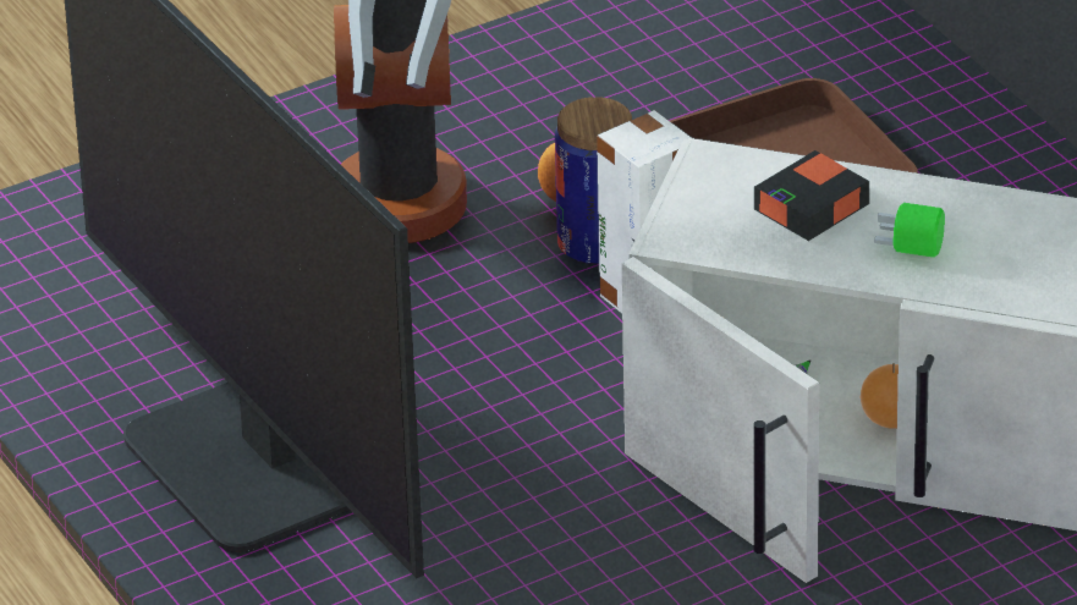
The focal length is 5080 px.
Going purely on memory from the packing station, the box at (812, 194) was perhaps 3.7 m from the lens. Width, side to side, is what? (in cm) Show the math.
Depth ≈ 461.1 cm
Endpoints: (772, 219), (851, 171)
Size in pixels = √((851 − 772)² + (219 − 171)²) = 92 px
Physical size = depth × size in pixels / focal length = 461.1 × 92 / 5080 = 8.4 cm
